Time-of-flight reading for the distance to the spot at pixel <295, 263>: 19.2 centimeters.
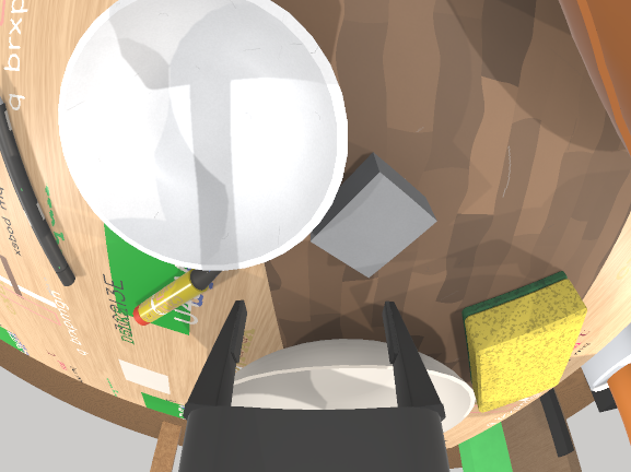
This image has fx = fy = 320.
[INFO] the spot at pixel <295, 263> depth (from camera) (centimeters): 19.2
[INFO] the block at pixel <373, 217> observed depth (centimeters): 14.4
